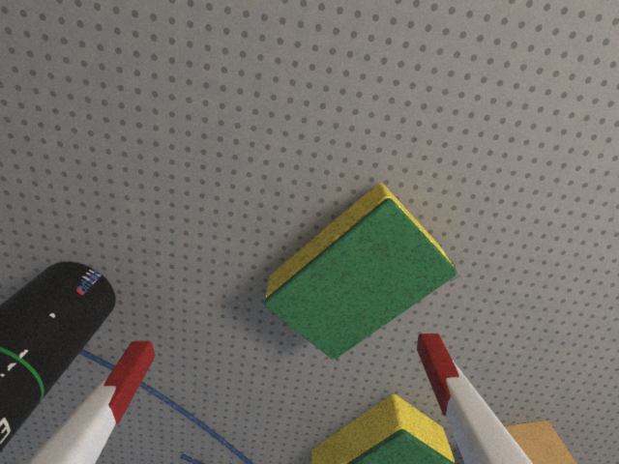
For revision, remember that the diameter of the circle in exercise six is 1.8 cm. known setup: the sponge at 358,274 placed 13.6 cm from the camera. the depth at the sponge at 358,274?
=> 13.6 cm
